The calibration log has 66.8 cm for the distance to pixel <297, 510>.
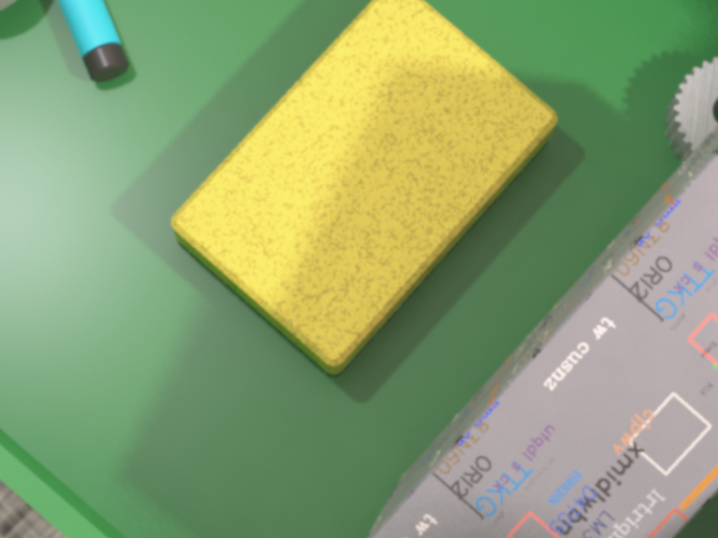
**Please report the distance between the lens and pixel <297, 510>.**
66.8 cm

